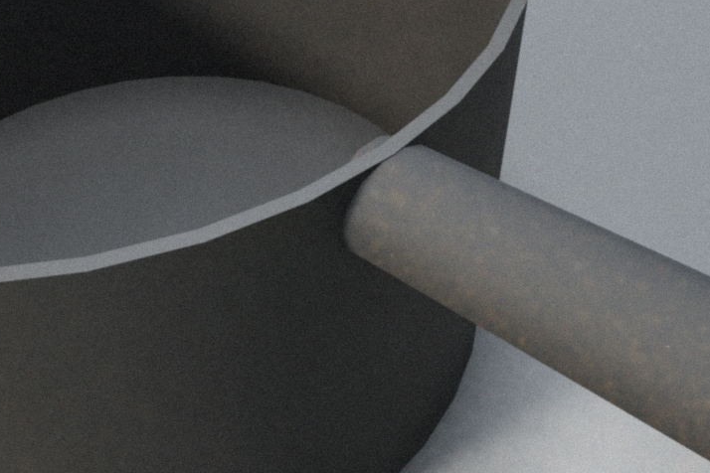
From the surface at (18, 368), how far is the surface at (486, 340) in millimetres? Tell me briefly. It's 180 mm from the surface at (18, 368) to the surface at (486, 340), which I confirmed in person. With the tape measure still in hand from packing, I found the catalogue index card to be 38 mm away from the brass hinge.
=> I get 180 mm.
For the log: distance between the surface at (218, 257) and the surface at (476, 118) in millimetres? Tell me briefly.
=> It comes to 70 mm.
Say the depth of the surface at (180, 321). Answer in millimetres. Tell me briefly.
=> Depth: 191 mm.
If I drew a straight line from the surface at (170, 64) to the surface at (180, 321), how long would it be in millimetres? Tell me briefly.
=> 253 mm
